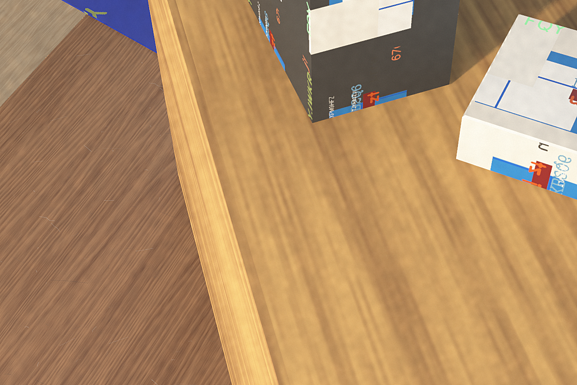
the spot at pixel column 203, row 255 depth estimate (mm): 720
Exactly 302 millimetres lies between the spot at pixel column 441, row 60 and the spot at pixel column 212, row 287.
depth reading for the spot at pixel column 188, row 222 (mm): 810
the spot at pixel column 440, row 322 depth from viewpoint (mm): 378
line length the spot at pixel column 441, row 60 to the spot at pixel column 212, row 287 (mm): 302
